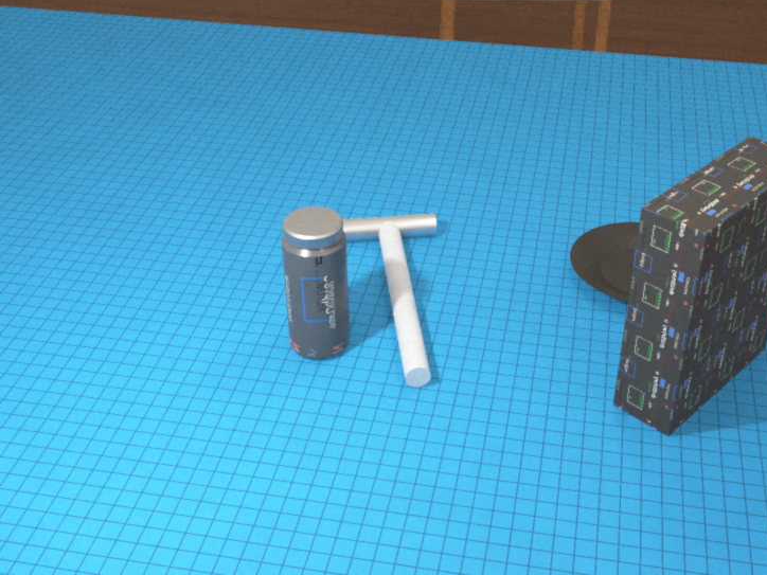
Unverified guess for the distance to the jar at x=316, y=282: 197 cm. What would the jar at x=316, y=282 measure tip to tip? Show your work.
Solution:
Depth ≈ 102.3 cm
Opposite edges: (311, 206), (320, 358)
Size in the image = √((320 − 311)² + (358 − 206)²) = 152 px
Focal length ≈ 1050 px
Actual size = depth × size in the image / focal length = 102.3 × 152 / 1050 = 14.8 cm
